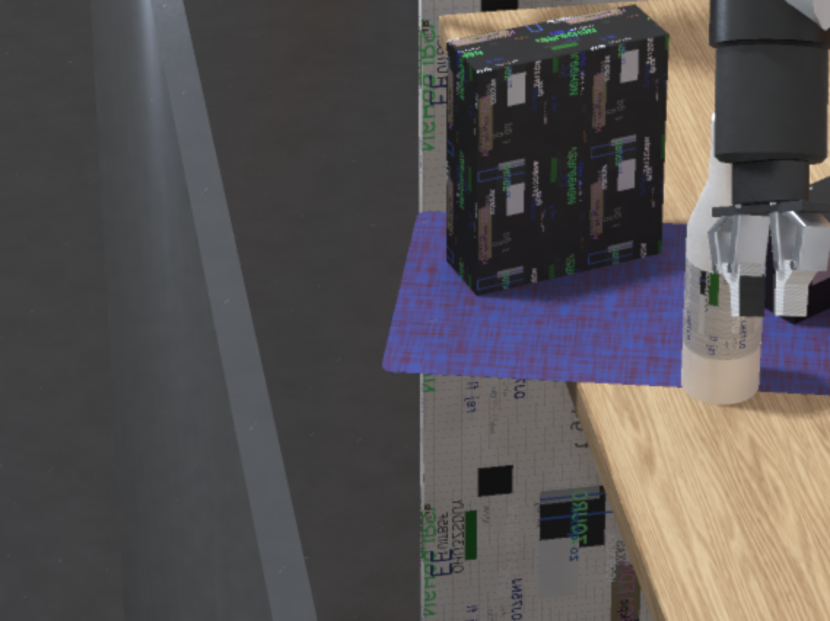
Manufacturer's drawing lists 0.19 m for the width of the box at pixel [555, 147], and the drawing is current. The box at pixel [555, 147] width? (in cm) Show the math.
Real size = 19.0 cm, as given
Answer: 19.0 cm
